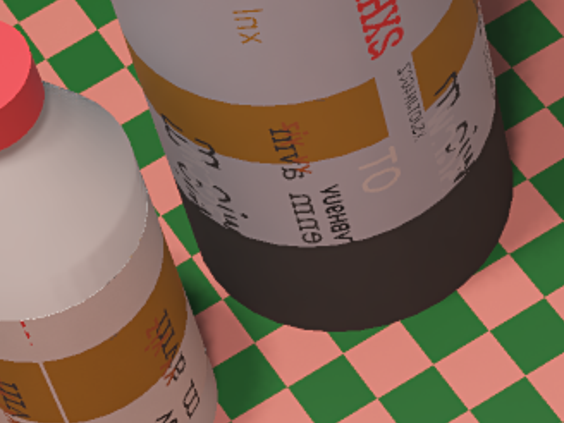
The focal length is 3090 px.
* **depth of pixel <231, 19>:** 70.7cm
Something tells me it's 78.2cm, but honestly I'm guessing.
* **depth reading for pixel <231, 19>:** 70.7cm
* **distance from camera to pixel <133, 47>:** 74.9cm
